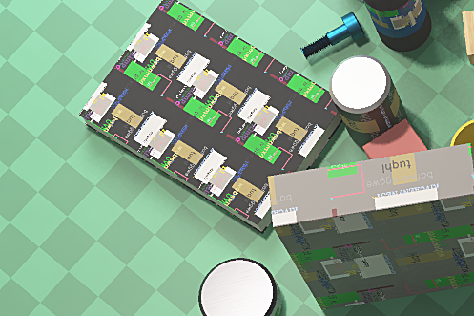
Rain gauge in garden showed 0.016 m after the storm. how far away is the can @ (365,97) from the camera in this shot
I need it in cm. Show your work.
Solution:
True span ≈ 6.5 cm
Edges: (338, 111), (393, 83)
Apparent span = √((393 − 338)² + (111 − 83)²) = 62 px
Focal length ≈ 3500 px
Distance from the camera = focal length × true span / apparent span = 3500 × 6.5 / 62 = 366.9 cm
